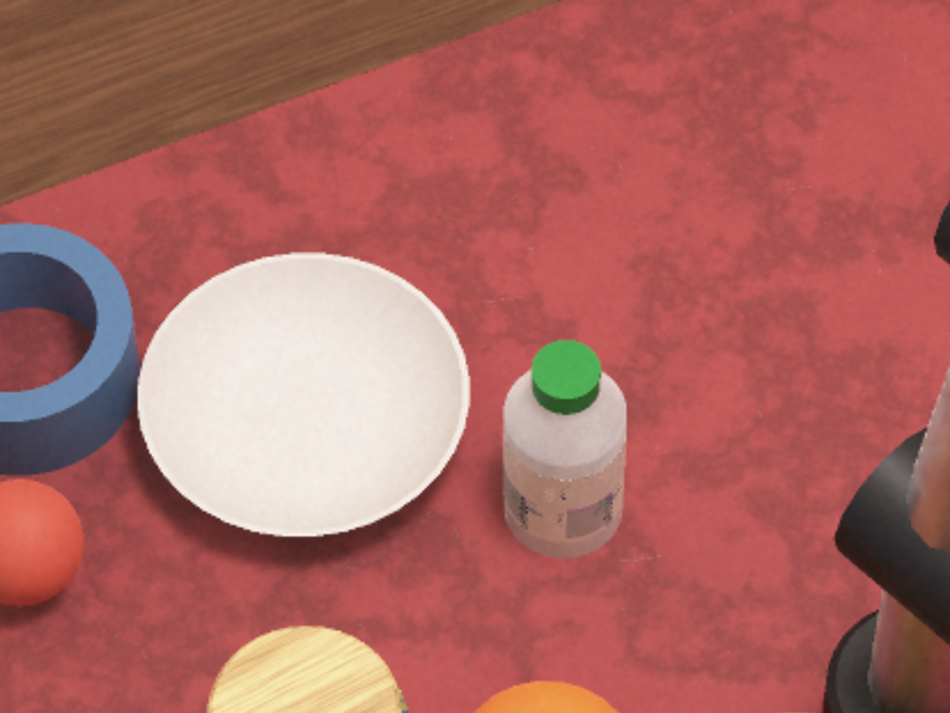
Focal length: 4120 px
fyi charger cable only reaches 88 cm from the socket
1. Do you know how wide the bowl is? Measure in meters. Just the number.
0.15
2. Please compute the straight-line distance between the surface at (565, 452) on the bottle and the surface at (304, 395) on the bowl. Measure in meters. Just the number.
0.17
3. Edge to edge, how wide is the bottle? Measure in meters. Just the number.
0.05
